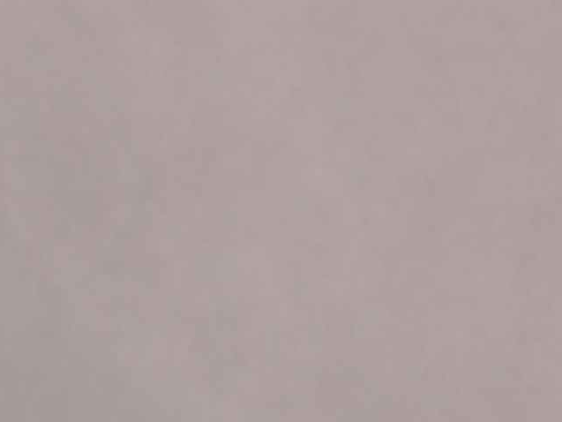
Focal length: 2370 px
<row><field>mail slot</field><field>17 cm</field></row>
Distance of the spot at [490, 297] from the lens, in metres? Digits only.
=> 0.304
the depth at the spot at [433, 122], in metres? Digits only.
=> 0.3
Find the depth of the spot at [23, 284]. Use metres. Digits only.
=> 0.383
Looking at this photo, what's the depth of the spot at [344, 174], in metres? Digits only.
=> 0.316
